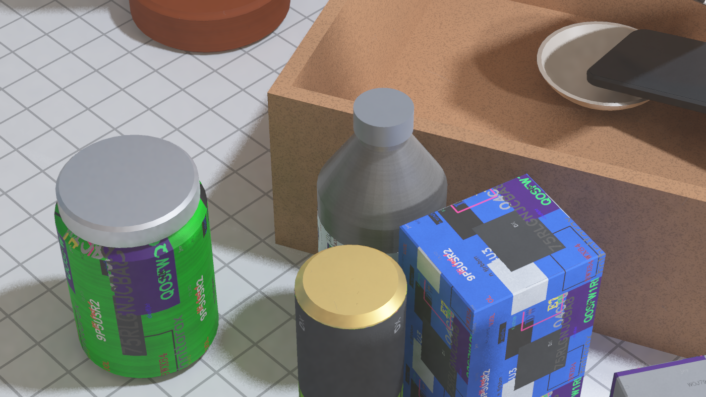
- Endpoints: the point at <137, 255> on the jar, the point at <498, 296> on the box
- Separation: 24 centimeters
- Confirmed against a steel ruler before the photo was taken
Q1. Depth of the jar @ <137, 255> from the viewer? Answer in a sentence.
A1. Seen from the camera, the jar @ <137, 255> lies at a depth of 91.9 centimeters.

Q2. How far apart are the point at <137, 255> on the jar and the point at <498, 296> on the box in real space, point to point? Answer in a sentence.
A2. From the point at <137, 255> on the jar to the point at <498, 296> on the box it is 24 centimeters.

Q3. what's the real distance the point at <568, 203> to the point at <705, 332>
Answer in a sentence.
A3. From the point at <568, 203> to the point at <705, 332> it is 14.1 centimeters.

